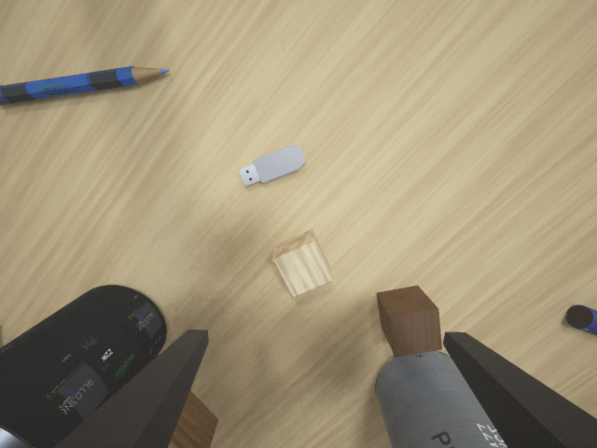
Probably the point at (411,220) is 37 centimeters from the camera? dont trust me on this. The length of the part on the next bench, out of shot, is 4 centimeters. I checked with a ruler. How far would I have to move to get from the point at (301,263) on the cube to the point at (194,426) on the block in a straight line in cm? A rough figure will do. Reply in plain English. The vector from the point at (301,263) on the cube to the point at (194,426) on the block has a length of 17 centimeters.
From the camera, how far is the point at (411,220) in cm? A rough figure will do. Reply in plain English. The point at (411,220) sits 19 centimeters from the camera.
